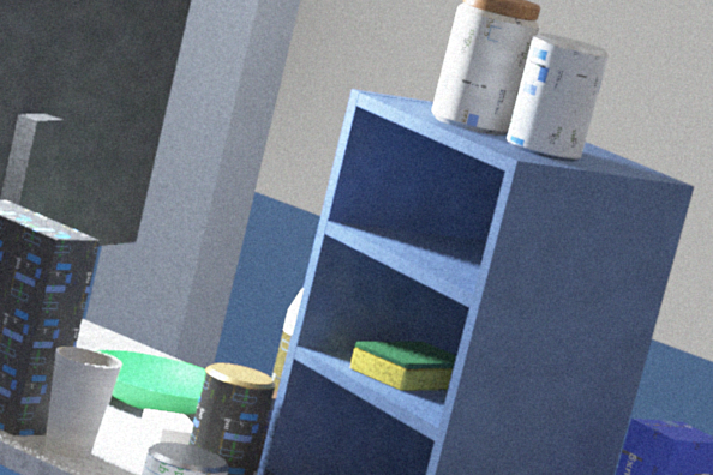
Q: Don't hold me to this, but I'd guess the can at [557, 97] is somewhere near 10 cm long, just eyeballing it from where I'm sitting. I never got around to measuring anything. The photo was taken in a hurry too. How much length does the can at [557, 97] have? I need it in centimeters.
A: The true length of the can at [557, 97], not its pixel size, is 11 cm.
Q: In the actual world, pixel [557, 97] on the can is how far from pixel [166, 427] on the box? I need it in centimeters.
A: The direct distance between pixel [557, 97] on the can and pixel [166, 427] on the box works out to 58 cm.
